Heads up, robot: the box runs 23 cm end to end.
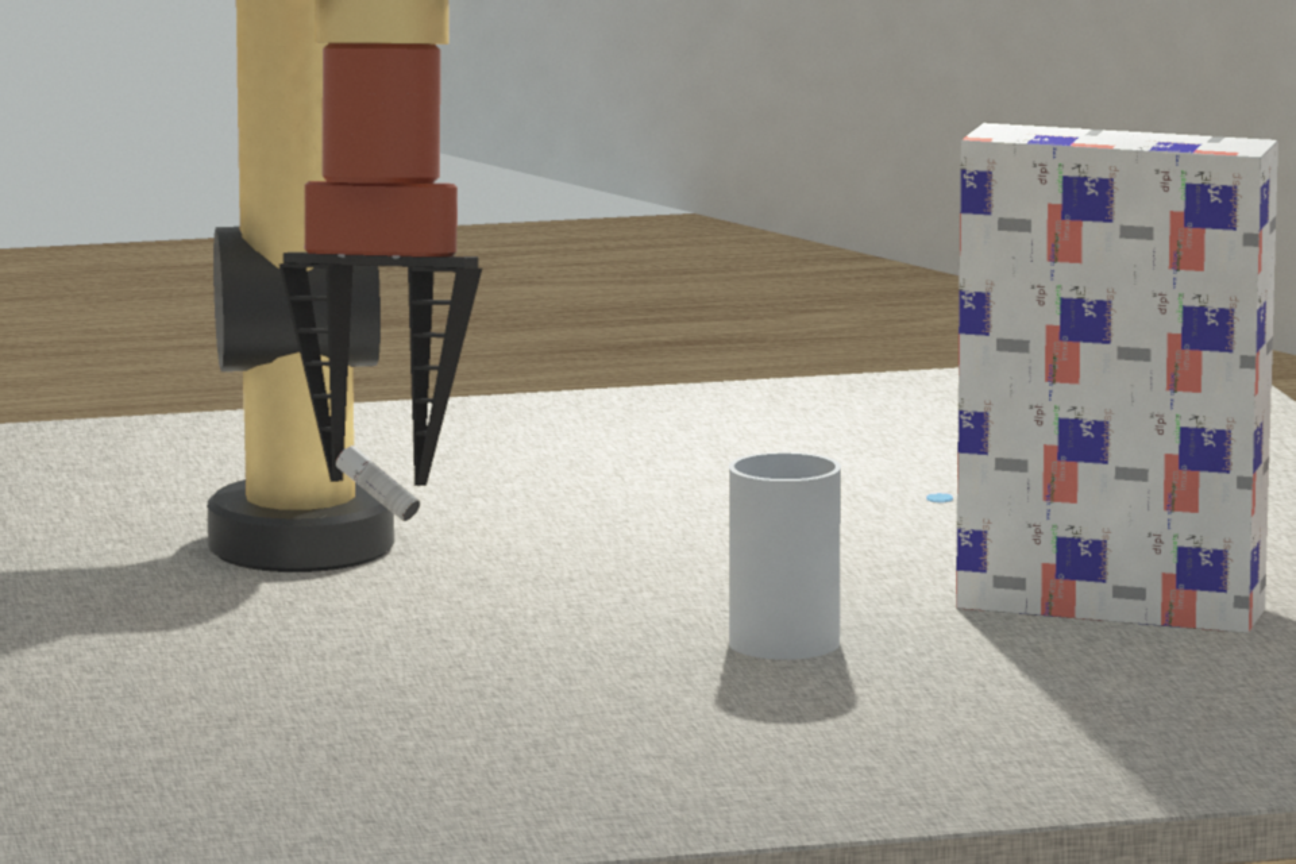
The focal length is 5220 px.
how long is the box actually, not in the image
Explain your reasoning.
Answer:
Physical size ≈ 23.0 cm (from the question)
There's nothing to calculate: the length is 23.0 cm.
